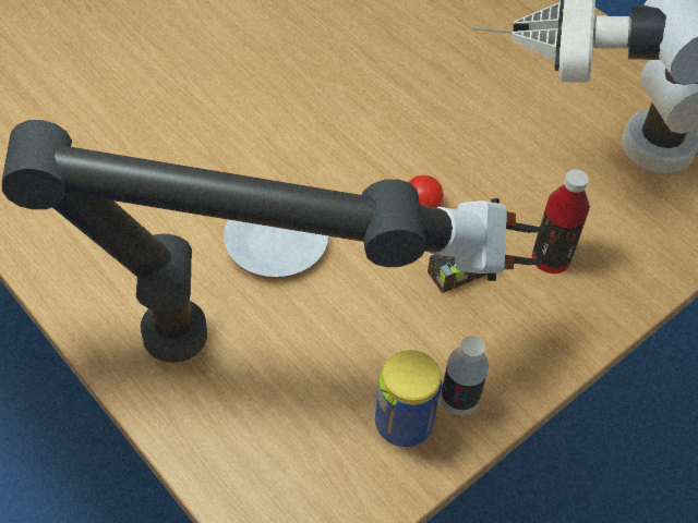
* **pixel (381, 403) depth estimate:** 126 cm.
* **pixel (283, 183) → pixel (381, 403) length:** 32.1 cm.
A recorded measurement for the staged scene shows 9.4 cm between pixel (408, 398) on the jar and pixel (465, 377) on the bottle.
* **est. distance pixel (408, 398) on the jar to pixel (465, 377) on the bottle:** 9.4 cm.
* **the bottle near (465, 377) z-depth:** 126.9 cm.
